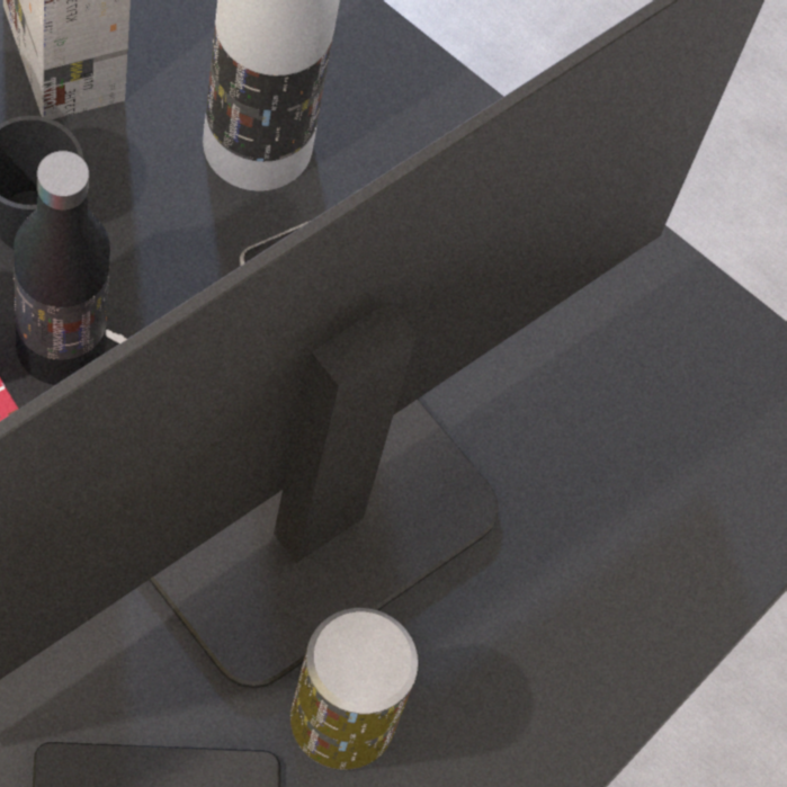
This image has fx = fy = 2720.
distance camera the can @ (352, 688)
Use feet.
Approx. 5.3 feet.
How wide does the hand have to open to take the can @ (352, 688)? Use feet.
Approx. 0.2 feet.
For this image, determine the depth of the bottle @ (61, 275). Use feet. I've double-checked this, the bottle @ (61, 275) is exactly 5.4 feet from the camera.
5.4 feet.
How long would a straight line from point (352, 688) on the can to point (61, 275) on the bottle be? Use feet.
Approx. 1 foot.
